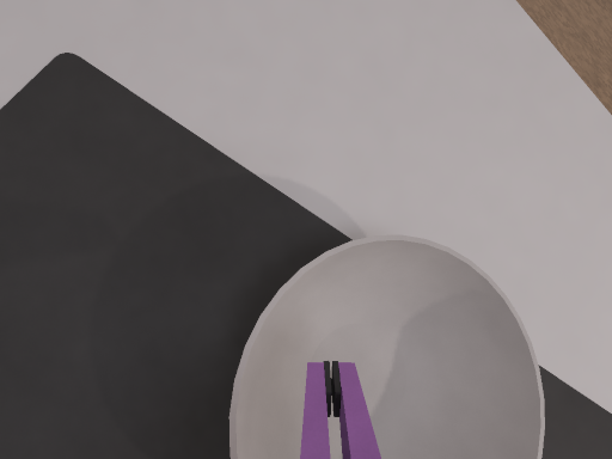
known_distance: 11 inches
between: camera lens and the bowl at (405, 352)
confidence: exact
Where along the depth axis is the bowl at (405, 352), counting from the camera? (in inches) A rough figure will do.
11 inches.
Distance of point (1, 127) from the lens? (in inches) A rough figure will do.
Approx. 9 inches.
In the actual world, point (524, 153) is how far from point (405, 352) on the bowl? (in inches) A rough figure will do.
Approx. 10 inches.
